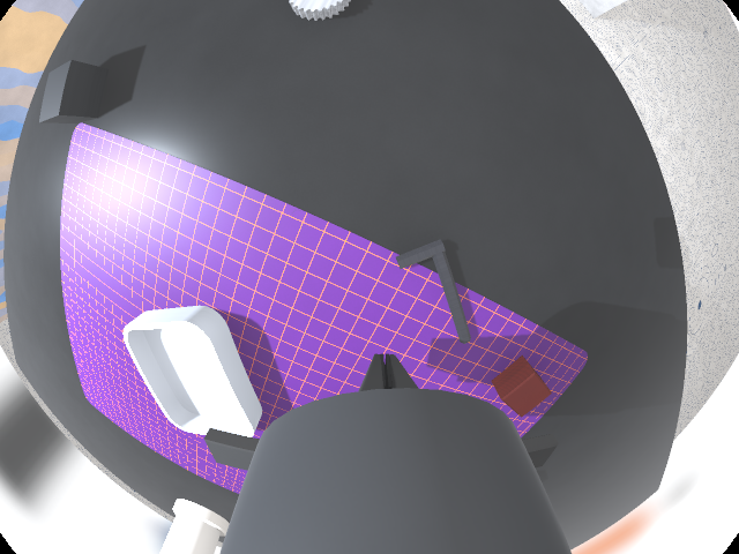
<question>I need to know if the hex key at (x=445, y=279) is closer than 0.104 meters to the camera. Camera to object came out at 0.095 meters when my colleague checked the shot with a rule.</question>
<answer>yes</answer>
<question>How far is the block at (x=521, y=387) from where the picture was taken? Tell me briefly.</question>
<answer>Depth: 0.1 meters.</answer>
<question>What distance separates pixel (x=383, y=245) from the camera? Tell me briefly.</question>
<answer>0.096 meters.</answer>
